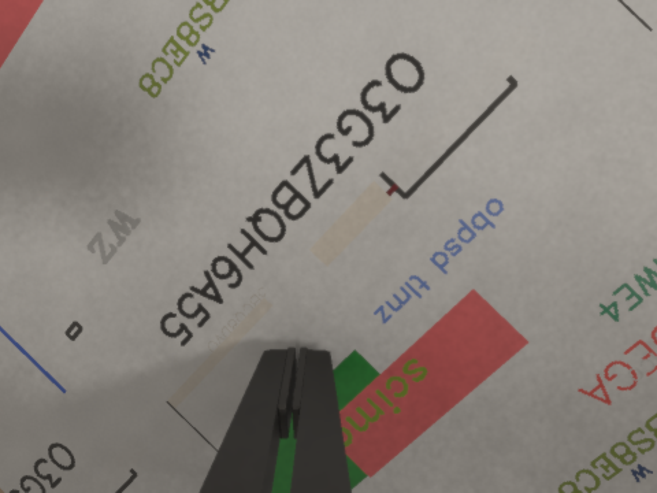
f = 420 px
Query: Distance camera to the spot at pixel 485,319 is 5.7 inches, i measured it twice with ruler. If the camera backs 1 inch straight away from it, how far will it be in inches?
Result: 6.7 inches
